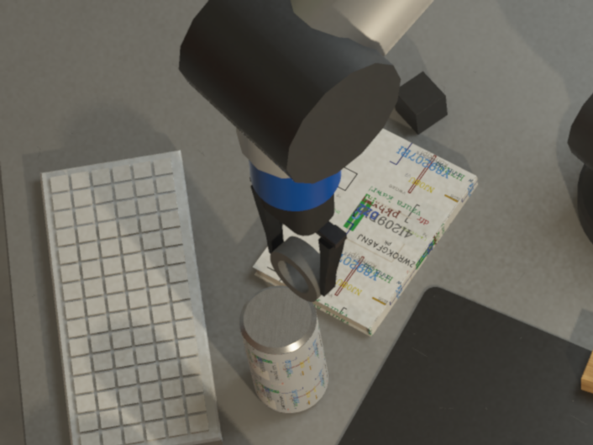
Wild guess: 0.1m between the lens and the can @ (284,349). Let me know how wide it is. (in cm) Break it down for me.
Distance ≈ 240.3 cm
Endpoints: (248, 358), (321, 340)
Span in pixels = √((321 - 248)² + (358 - 340)²) = 75 px
Focal length ≈ 2820 px
Real span = distance · span in pixels / focal length = 240.3 · 75 / 2820 = 6.4 cm
